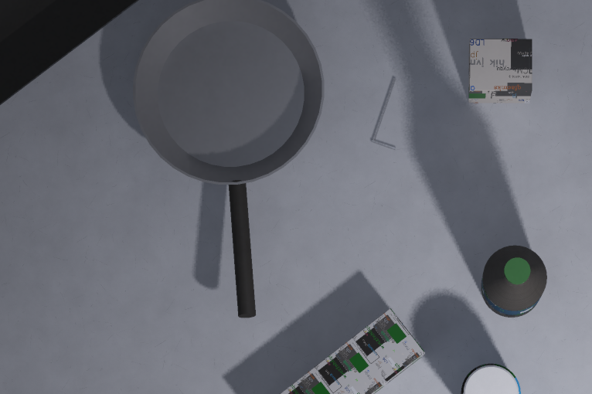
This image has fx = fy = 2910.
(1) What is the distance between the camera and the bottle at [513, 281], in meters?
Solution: The depth is 3.34 meters.
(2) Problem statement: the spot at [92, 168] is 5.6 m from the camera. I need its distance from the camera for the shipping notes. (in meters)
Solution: According to the information above, 5.6 meters.
